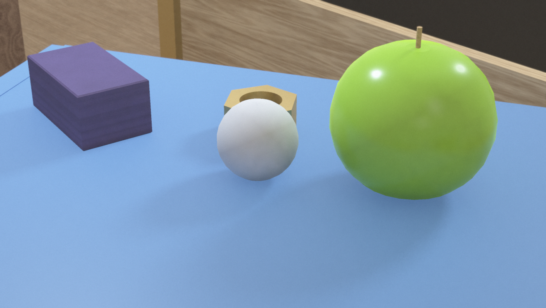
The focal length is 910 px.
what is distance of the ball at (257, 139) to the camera around 44.9 centimetres
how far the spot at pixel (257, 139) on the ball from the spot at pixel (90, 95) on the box around 10.5 centimetres
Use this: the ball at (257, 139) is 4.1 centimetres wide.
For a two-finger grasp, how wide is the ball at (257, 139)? 4.1 centimetres
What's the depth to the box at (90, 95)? around 48.8 centimetres
